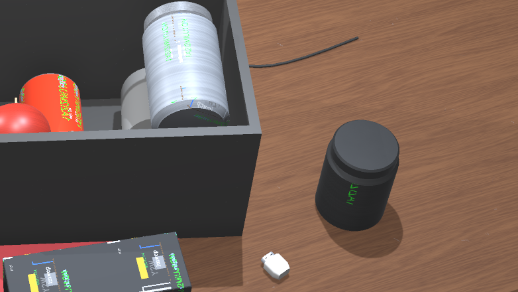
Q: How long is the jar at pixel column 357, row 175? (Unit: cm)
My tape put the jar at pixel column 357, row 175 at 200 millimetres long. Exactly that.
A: 20
